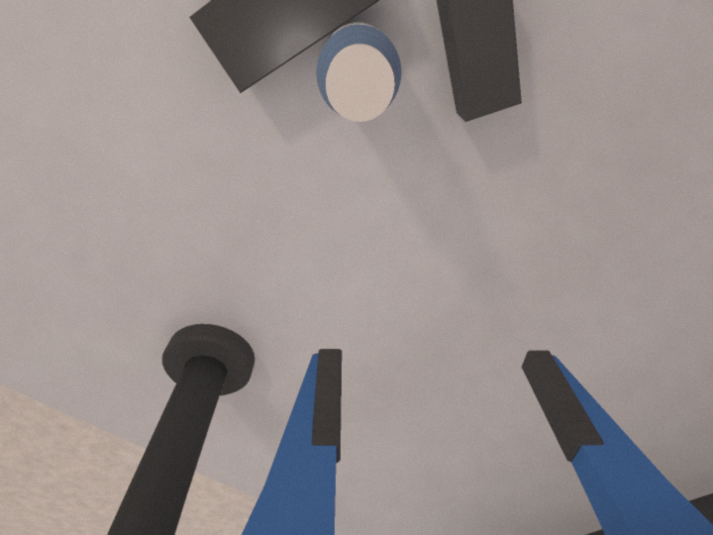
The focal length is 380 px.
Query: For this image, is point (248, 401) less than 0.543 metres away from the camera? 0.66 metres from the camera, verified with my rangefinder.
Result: No.
